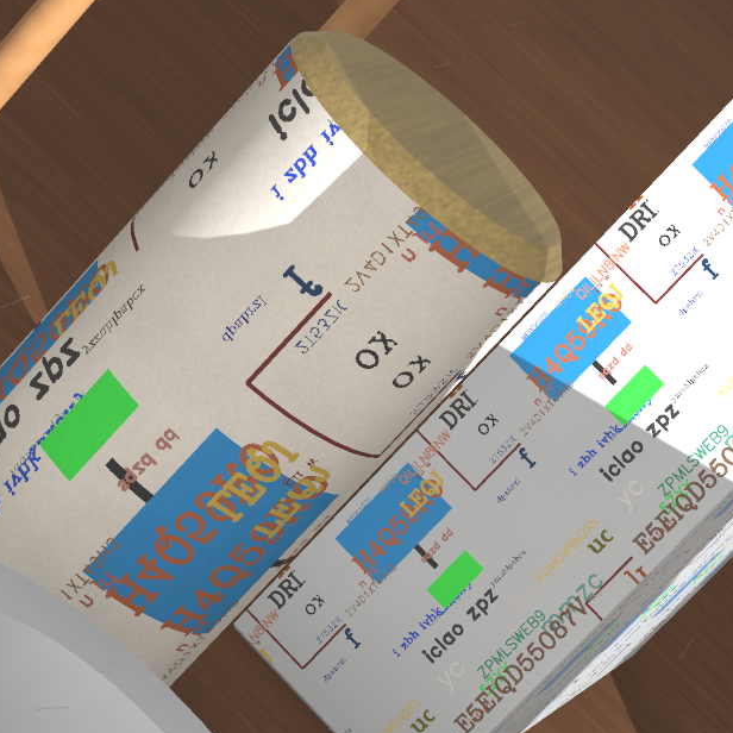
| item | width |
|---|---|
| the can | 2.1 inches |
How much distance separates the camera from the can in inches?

19.9 inches

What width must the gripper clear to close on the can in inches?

2.1 inches

